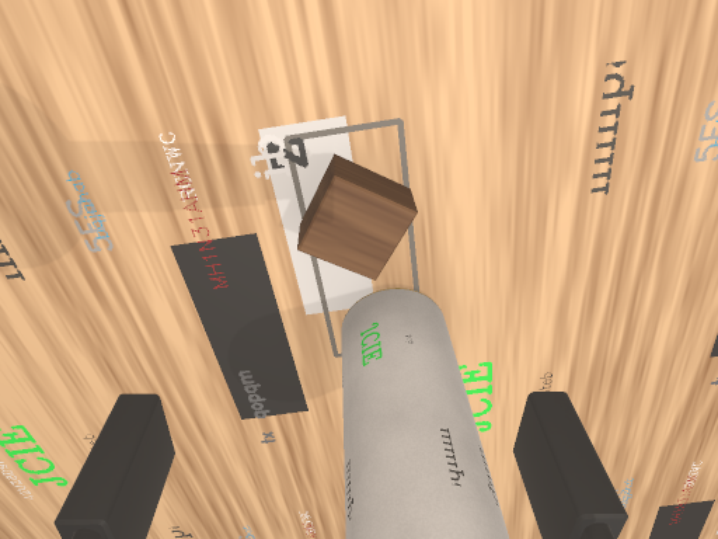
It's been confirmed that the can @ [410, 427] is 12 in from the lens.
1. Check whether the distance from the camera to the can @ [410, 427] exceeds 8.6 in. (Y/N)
Y
